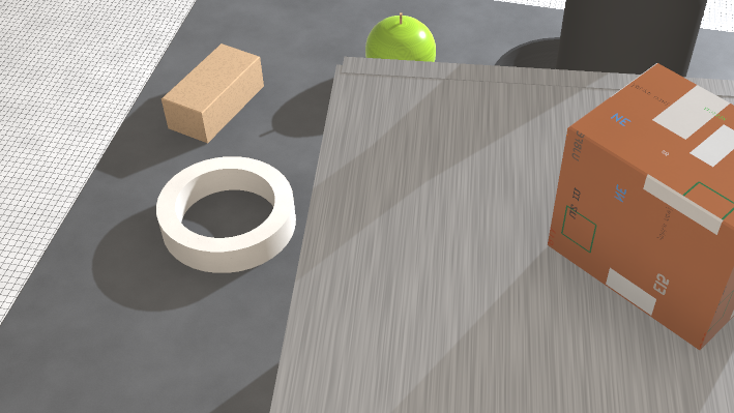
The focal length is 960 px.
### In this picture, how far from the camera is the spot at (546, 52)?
The camera is 86.4 centimetres from the spot at (546, 52).

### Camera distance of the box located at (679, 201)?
Estimated at 36.9 centimetres.

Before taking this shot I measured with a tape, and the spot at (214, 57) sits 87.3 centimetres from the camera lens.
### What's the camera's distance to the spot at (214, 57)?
The answer is 87.3 centimetres.

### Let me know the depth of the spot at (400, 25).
86.1 centimetres from the camera.

